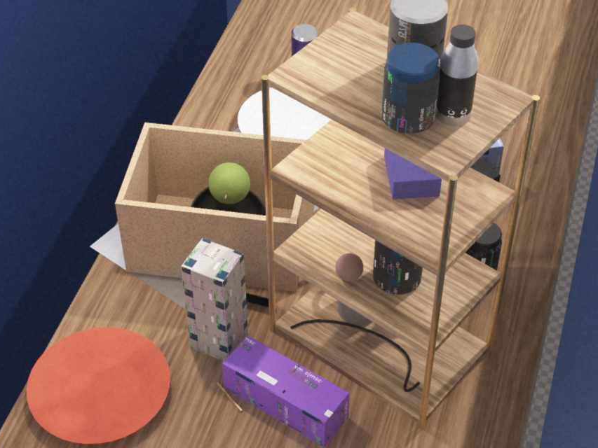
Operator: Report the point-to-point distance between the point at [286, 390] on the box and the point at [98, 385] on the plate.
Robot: 0.31 m
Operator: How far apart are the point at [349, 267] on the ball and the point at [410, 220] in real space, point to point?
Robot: 0.16 m
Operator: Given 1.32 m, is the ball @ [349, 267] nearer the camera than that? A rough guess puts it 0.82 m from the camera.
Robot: no
